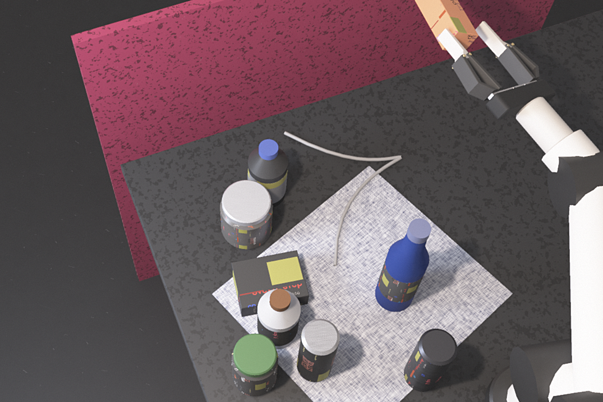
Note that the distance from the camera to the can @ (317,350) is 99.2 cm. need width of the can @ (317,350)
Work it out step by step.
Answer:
Distance from the camera = 99.2 cm (given)
Edges: (299, 346), (335, 354)
Apparent size = √((335 − 299)² + (354 − 346)²) = 37 px
Focal length ≈ 860 px
Physical size = distance from the camera × apparent size / focal length = 99.2 × 37 / 860 = 4.3 cm
